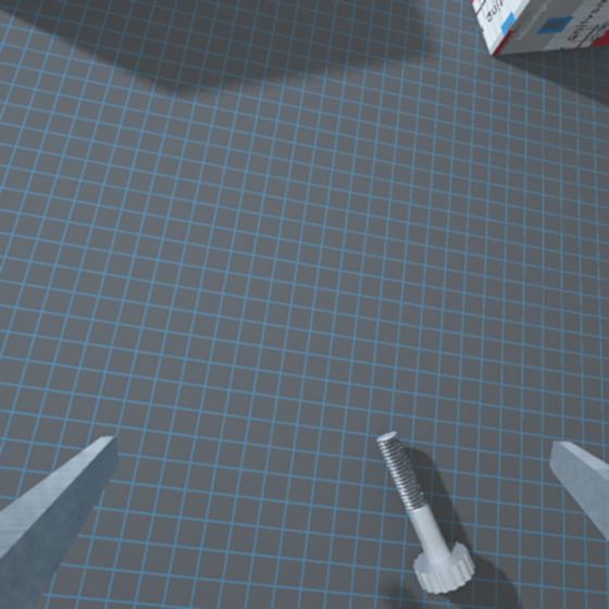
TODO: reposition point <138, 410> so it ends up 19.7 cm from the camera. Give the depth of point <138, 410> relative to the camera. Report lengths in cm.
15.7 cm
